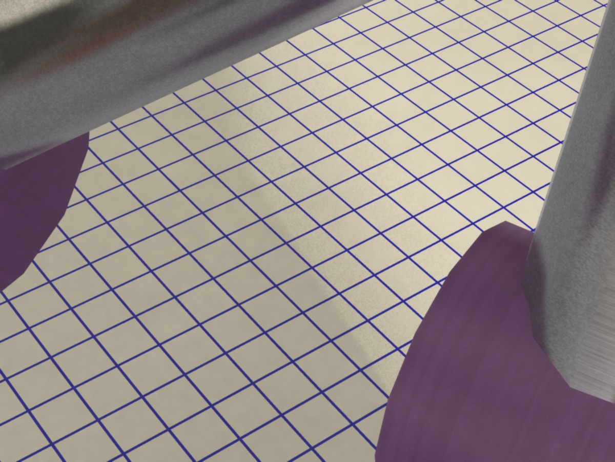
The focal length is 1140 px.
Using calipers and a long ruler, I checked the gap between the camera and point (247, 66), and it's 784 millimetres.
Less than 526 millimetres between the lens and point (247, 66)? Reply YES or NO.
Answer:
NO
